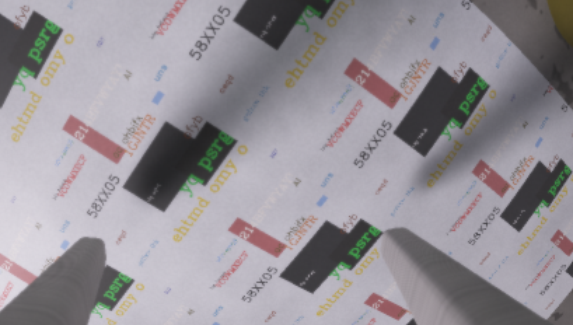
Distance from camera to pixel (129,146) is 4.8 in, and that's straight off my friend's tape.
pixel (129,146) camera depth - 4.8 in.
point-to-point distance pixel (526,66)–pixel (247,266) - 4.3 in.
